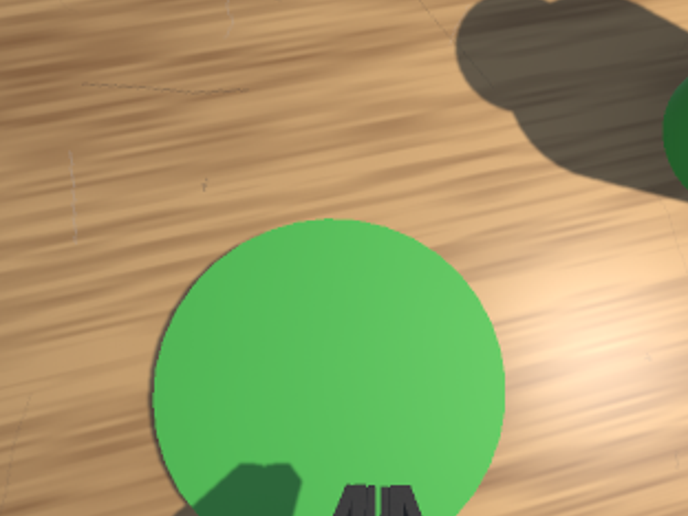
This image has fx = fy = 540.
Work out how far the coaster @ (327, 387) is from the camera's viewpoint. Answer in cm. ~15.4 centimetres
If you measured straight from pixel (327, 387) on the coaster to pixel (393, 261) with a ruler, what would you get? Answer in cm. ~4.2 centimetres
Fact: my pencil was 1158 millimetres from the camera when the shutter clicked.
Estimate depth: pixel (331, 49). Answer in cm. ~17.9 centimetres
